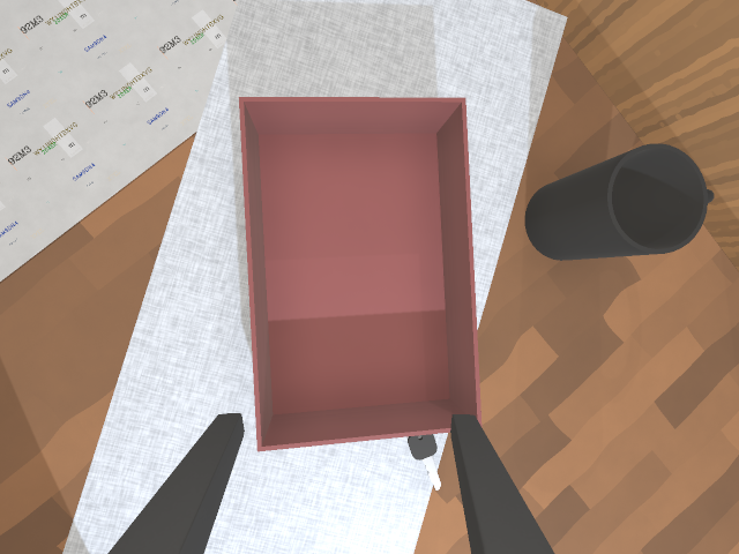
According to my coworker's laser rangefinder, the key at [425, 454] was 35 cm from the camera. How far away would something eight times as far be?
That comes to 280 cm.
